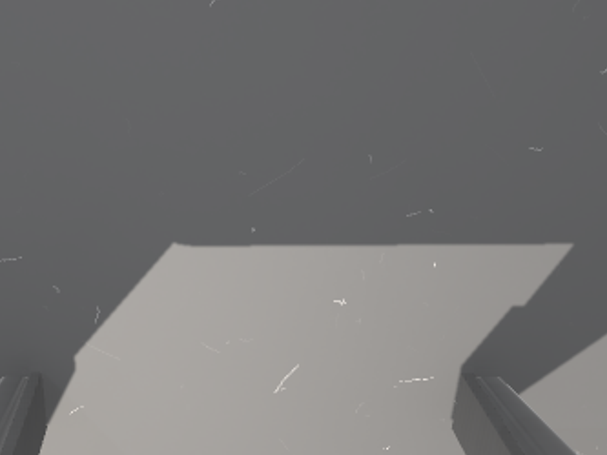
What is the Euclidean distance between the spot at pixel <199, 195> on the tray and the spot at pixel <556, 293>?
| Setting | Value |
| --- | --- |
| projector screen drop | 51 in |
about 2.4 in
